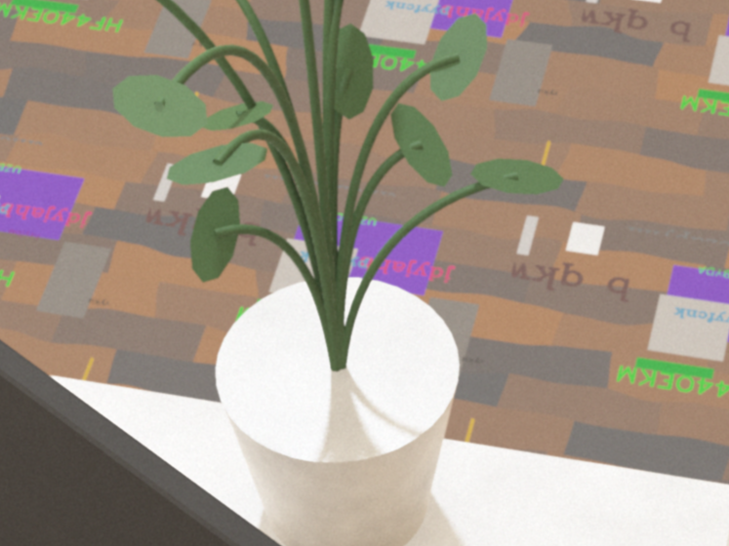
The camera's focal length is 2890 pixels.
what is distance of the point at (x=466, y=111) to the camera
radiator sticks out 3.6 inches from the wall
Around 106.4 inches
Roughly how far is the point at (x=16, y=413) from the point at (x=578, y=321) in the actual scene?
Around 71.6 inches
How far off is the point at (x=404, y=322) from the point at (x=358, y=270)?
Around 52.3 inches
